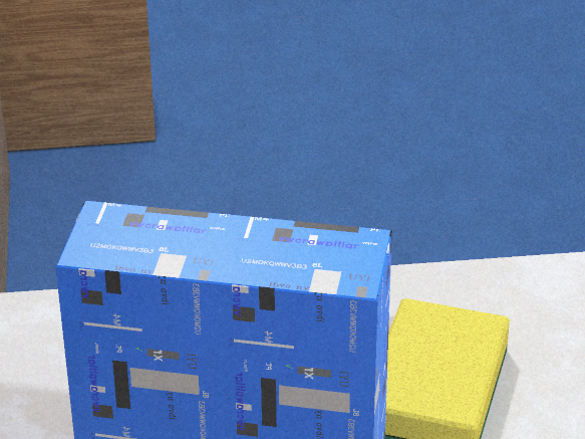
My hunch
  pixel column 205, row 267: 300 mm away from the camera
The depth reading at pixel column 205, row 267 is 877 mm.
